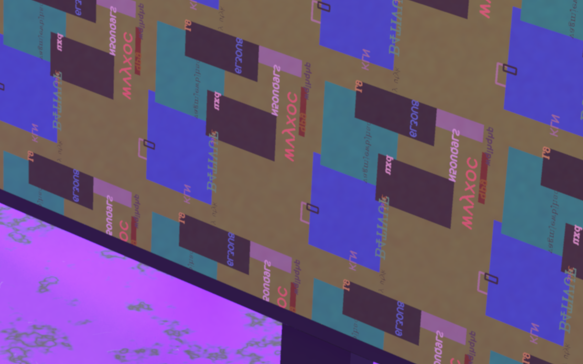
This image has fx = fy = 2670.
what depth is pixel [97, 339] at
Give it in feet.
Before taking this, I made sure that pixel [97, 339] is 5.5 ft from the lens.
5.5
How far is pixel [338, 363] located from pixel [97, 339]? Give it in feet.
0.9
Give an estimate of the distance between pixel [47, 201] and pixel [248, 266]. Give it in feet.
0.5
